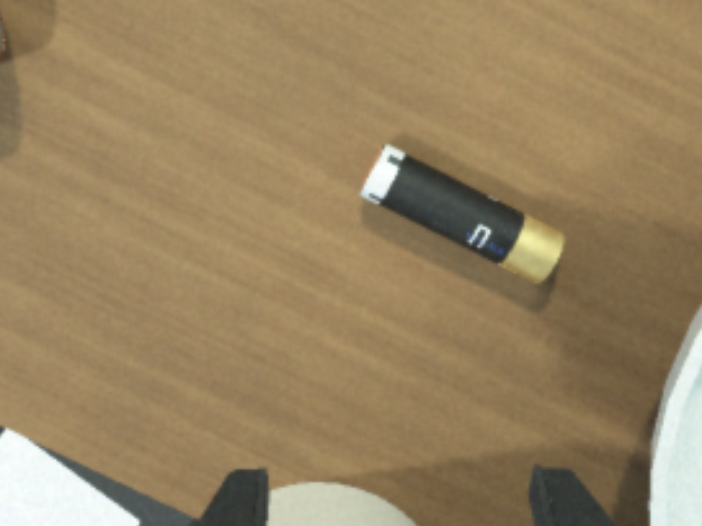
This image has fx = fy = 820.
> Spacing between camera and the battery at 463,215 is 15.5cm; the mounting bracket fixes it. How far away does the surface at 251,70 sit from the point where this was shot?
~16cm
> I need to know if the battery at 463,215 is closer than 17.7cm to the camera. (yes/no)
yes
